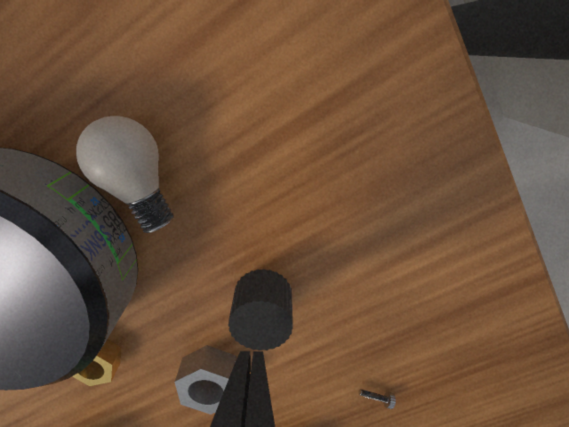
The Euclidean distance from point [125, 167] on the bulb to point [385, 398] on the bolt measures 15.6 cm.
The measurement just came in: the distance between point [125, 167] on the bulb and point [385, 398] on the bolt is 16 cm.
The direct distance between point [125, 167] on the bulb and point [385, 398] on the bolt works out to 16 cm.
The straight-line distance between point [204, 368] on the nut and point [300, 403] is 6.1 cm.
